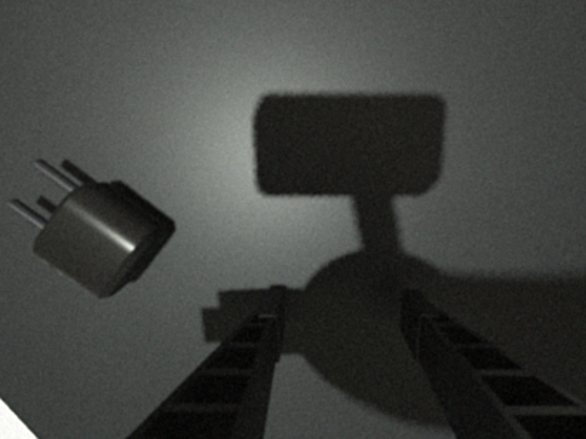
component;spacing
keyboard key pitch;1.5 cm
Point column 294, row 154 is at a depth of 11.1 cm.
